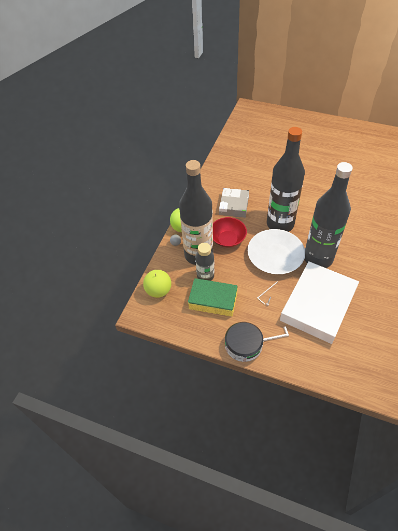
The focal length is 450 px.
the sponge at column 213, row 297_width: 76 mm
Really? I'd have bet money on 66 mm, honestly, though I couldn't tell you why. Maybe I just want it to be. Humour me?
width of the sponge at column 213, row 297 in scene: 76 mm
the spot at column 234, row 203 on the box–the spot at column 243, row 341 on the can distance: 426 mm
